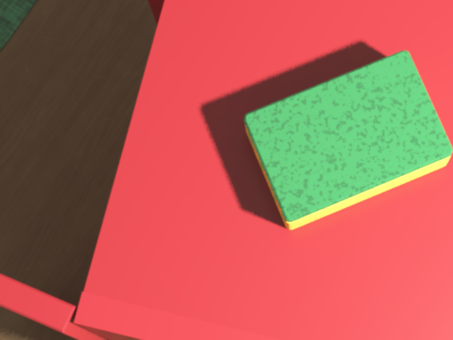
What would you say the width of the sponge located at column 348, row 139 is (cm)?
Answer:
6 cm.
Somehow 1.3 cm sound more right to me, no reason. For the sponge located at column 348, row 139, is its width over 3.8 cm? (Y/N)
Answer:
Y.
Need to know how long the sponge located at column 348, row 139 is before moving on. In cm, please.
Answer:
8.8 cm.
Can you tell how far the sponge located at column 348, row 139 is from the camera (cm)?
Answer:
64.5 cm.
